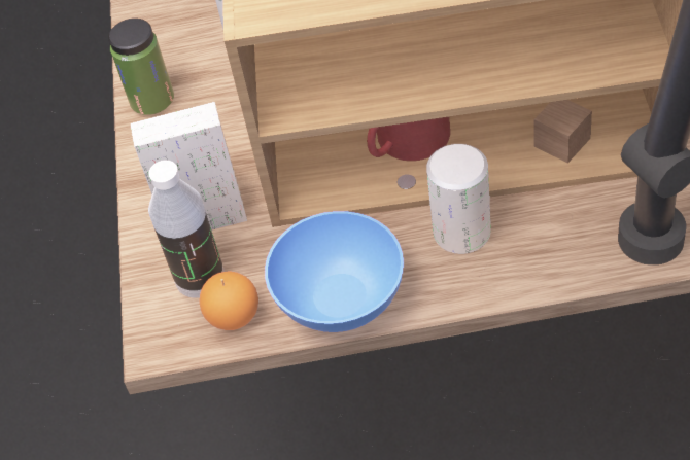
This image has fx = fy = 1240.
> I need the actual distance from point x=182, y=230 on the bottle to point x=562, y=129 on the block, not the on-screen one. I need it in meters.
0.46 metres
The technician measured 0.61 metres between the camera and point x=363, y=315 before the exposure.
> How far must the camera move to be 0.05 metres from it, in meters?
0.56 metres
